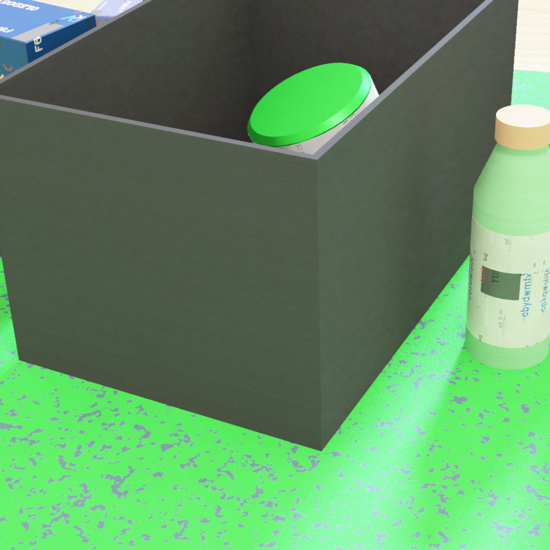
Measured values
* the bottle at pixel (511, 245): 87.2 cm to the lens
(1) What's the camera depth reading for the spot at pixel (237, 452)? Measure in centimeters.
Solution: 85.1 cm
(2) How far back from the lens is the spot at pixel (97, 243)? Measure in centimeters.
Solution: 85.6 cm
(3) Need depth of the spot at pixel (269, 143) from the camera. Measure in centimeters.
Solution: 98.9 cm
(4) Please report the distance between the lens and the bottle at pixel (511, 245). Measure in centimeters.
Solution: 87.2 cm
